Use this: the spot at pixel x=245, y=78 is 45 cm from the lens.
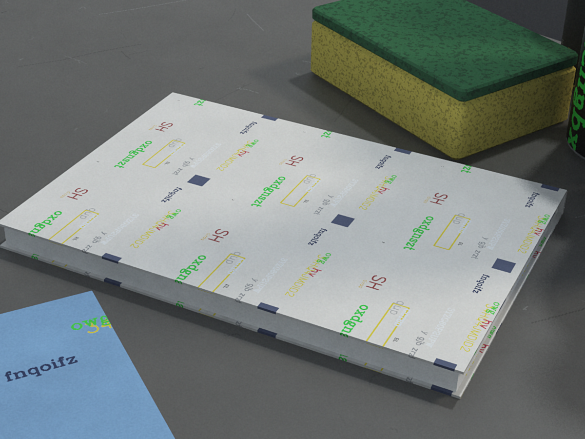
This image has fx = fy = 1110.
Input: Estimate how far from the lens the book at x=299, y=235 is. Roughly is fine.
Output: 34 cm
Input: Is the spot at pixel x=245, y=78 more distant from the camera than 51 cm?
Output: no
